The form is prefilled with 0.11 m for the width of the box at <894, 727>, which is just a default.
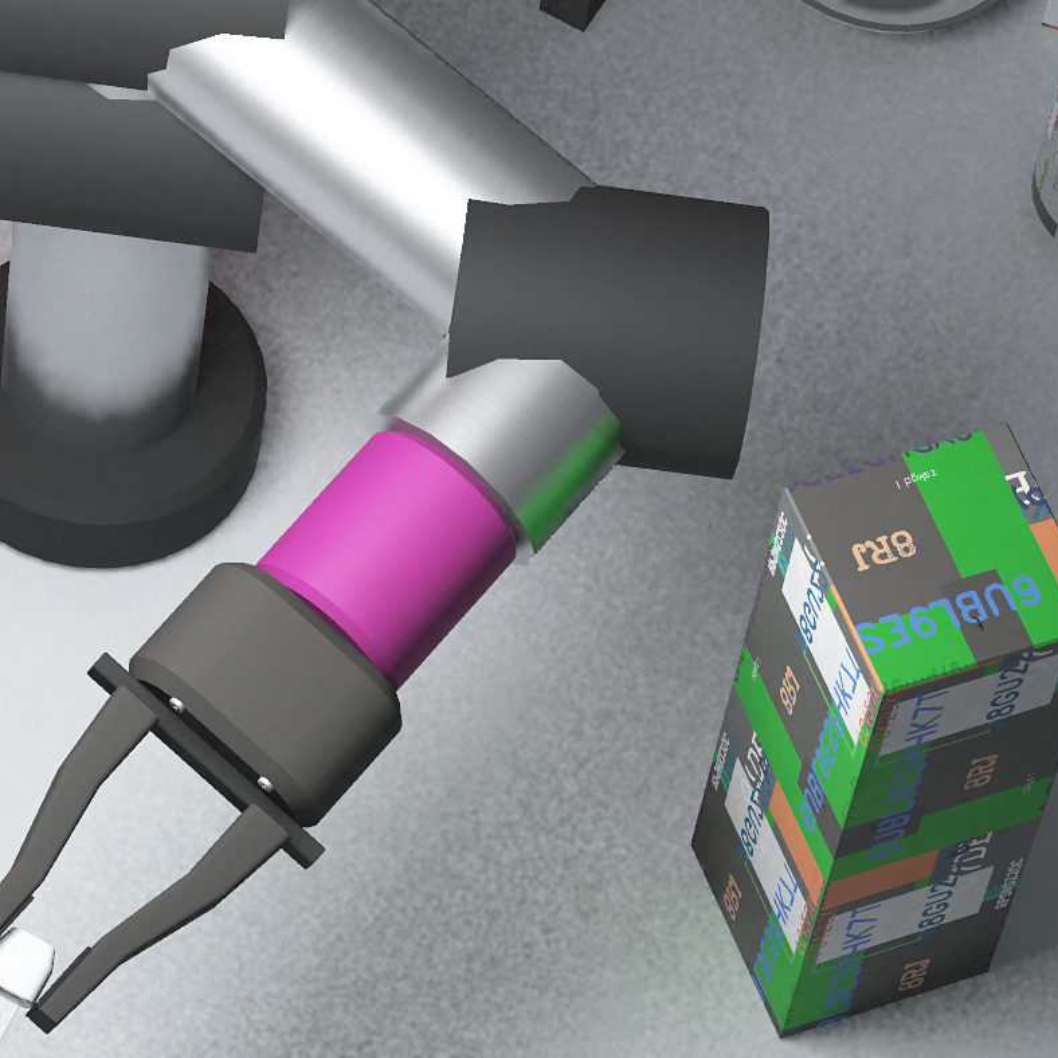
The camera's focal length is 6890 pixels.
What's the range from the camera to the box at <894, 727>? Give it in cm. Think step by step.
Physical size: about 10.5 cm
Opposite edges: (732, 688), (1056, 773)
Size in pixels = sqrt((1056 - 732)^2 + (773 - 688)^2) = 335 px
Distance from the camera = focal length * physical size / size in pixels = 6890 * 10.5 / 335 = 216.0 cm
